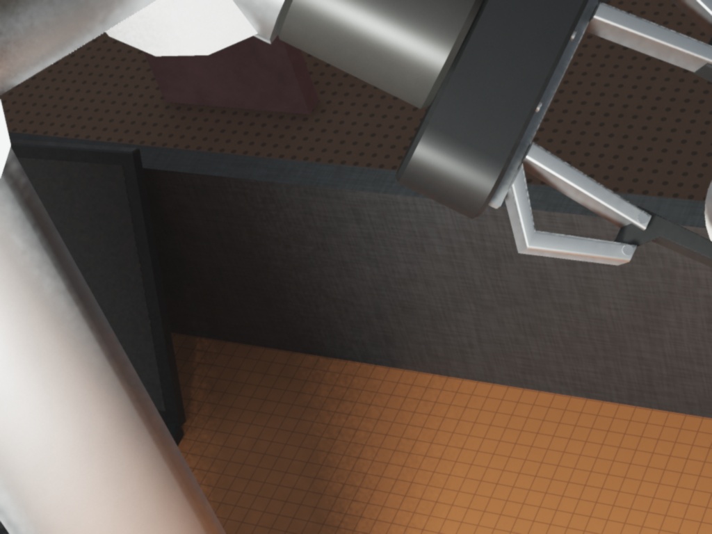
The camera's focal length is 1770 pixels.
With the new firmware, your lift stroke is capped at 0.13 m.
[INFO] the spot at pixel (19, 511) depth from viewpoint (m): 0.7
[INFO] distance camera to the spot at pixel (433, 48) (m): 0.73
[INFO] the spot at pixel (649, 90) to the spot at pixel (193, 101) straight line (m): 0.7
